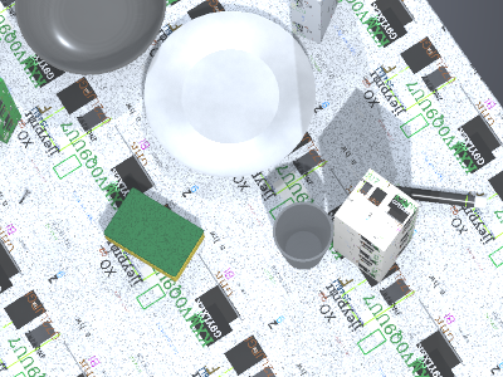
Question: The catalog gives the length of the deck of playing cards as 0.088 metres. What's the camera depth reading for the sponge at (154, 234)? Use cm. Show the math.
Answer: Physical span ≈ 10.5 cm
Edge pixels: (117, 211), (191, 257)
Span in the image = sqrt((191 - 117)^2 + (257 - 211)^2) = 87 px
Focal length ≈ 2320 px
Distance from the camera = focal length * physical span / span in the image = 2320 * 10.5 / 87 = 280.0 cm
